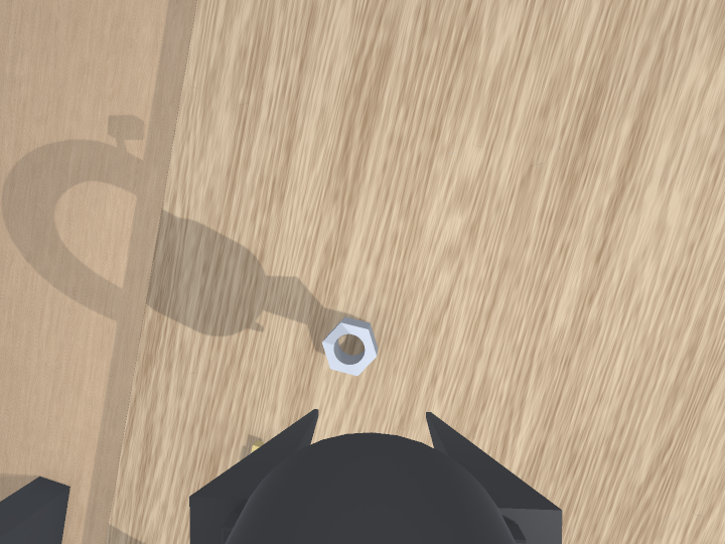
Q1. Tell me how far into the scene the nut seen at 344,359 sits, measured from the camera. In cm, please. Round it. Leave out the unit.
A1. 23

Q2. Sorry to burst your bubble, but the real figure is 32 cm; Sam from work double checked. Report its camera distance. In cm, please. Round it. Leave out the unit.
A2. 32

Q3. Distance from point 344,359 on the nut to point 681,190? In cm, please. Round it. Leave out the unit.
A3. 39

